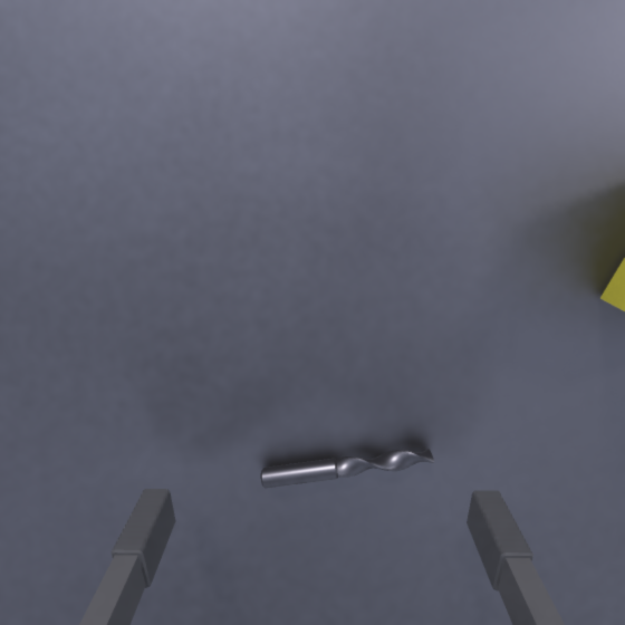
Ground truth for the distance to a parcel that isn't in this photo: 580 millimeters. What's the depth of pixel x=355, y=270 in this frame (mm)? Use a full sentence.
The z-distance from the camera to pixel x=355, y=270 is 125 millimeters.
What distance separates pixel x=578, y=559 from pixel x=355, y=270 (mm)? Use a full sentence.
A straight line from pixel x=578, y=559 to pixel x=355, y=270 would be 178 millimeters long.
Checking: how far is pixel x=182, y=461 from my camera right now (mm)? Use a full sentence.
Measured from the camera, pixel x=182, y=461 is 156 millimeters away.
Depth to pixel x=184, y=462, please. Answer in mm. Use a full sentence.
The depth of pixel x=184, y=462 is 157 millimeters.
